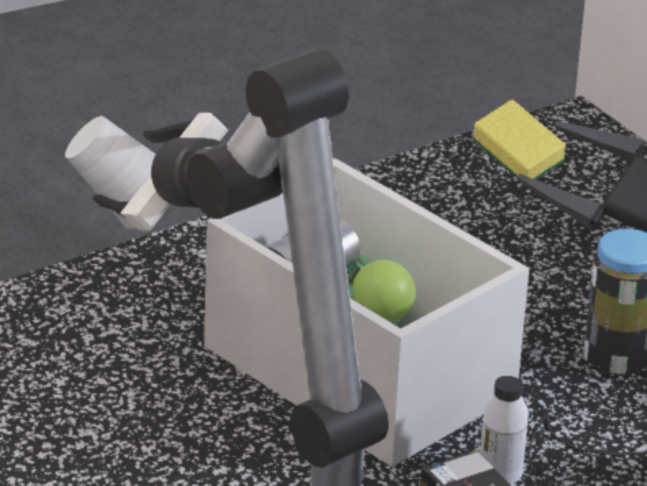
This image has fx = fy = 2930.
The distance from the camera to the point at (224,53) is 5.2 m.
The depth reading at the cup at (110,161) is 3.1 m.
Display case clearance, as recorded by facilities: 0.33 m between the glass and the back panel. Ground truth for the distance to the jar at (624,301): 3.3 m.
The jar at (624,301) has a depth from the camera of 3.3 m.
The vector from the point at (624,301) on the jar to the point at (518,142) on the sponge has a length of 0.3 m.
